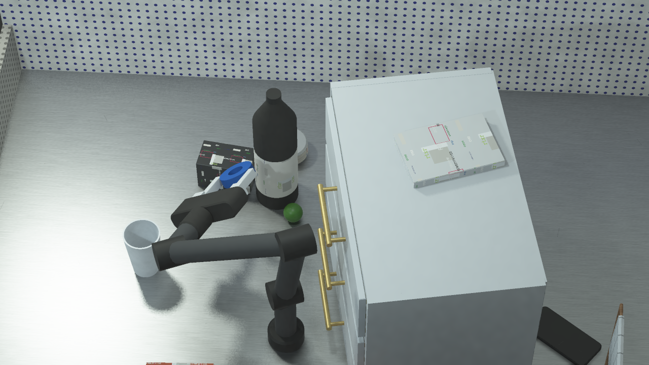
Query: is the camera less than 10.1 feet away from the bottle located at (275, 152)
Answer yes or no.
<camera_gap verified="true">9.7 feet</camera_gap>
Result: Yes.
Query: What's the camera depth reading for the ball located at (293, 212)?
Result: 10 feet.
